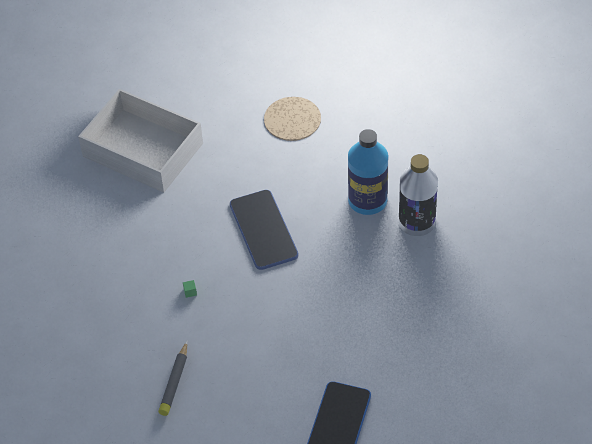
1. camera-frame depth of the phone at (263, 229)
The camera is 8.6 feet from the phone at (263, 229).
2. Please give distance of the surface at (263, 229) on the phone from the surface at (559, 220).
~1.7 feet
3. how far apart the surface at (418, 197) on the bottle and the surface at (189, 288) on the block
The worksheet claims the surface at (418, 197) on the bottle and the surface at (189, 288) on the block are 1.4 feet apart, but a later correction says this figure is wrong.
Estimated: 1.3 feet.
